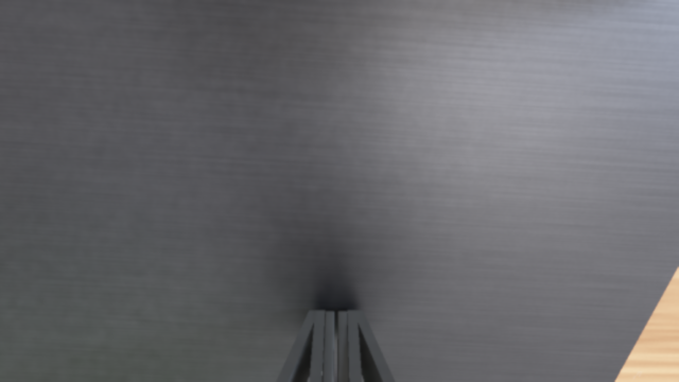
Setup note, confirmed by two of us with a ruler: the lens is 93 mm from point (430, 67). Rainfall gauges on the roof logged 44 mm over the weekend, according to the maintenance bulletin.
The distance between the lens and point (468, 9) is 87 mm.
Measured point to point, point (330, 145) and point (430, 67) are 32 mm apart.
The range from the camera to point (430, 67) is 93 mm.
